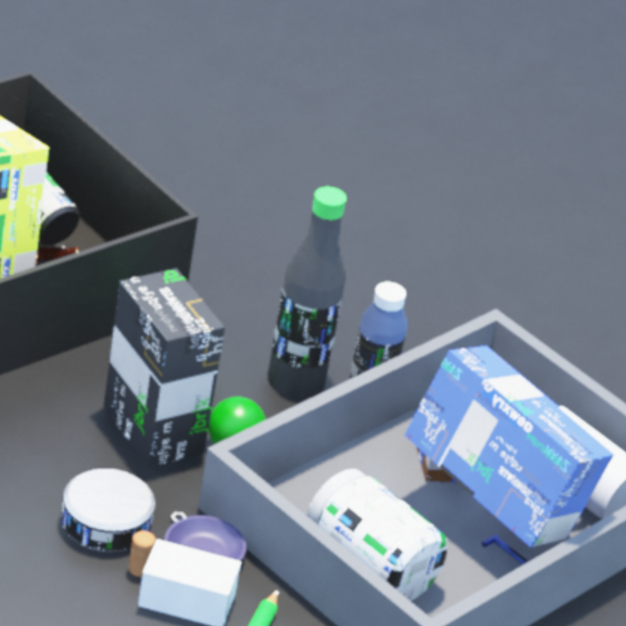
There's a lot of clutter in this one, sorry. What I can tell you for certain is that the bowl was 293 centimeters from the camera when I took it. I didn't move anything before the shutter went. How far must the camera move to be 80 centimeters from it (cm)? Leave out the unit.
213

